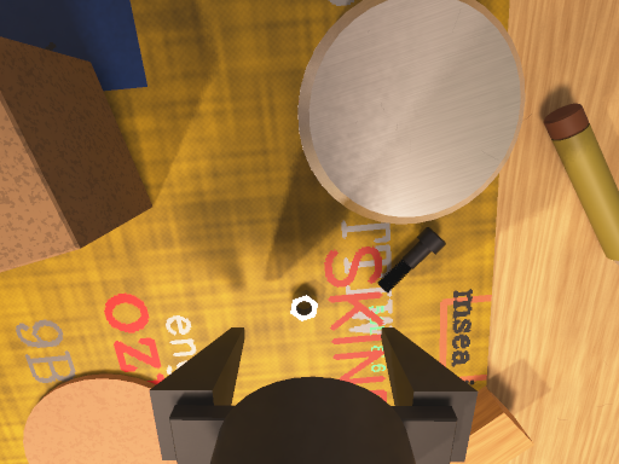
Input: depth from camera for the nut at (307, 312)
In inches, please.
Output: Approximately 7.5 inches.
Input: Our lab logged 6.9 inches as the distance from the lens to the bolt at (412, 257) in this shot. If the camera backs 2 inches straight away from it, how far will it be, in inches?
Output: 8.9 inches.
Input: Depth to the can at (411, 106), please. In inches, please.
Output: Approximately 5.2 inches.
